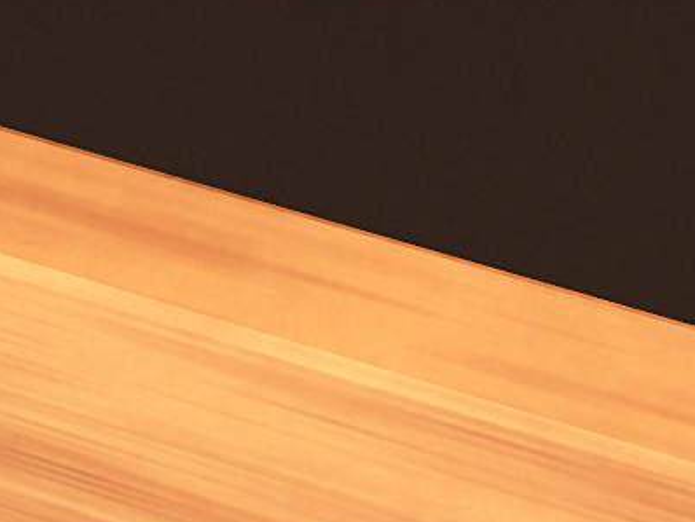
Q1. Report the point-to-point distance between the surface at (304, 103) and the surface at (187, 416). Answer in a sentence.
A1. A straight line from the surface at (304, 103) to the surface at (187, 416) would be 12.8 cm long.

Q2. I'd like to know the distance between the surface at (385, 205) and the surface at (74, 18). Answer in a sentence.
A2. A straight line from the surface at (385, 205) to the surface at (74, 18) would be 5 cm long.

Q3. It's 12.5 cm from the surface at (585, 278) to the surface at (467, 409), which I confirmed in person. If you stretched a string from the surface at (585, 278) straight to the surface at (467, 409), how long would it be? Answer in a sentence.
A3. The segment joining the surface at (585, 278) and the surface at (467, 409) has a length of 12.5 cm.

